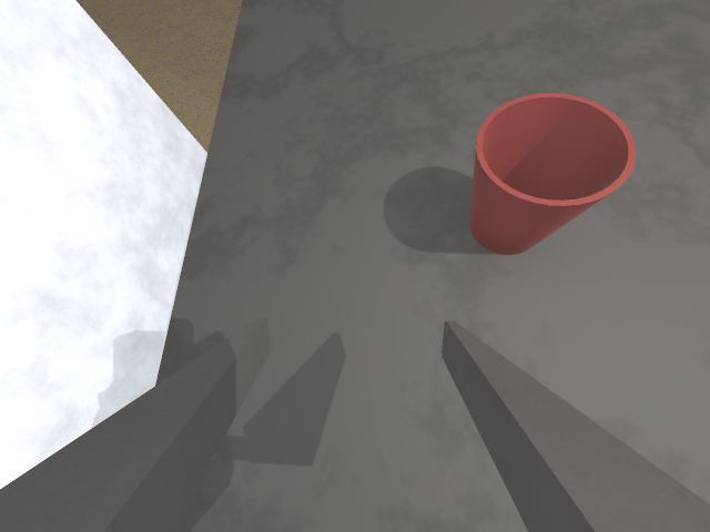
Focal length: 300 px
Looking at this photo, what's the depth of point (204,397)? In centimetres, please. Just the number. 7
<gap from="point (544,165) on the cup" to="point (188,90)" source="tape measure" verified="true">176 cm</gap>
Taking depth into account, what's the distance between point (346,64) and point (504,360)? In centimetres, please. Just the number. 36
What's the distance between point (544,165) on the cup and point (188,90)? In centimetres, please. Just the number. 176
